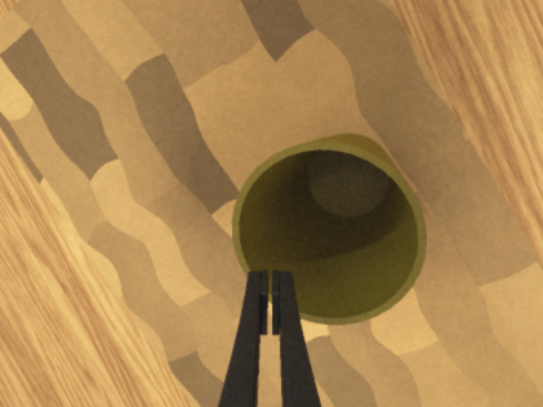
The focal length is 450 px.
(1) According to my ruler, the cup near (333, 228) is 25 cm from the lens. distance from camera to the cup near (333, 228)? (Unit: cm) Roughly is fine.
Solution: 25 cm
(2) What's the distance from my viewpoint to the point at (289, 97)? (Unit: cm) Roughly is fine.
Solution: 26 cm
